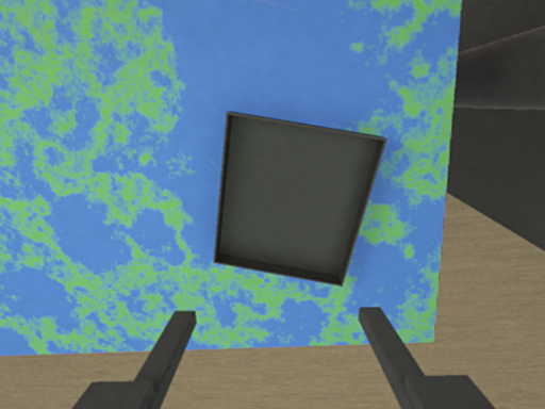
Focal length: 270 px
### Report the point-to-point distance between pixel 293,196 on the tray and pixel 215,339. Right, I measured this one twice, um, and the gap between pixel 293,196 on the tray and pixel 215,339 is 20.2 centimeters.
20.2 centimeters

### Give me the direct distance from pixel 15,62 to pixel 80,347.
approximately 32.7 centimeters

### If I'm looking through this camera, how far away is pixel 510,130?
approximately 46.8 centimeters

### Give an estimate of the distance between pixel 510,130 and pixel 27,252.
approximately 73.1 centimeters

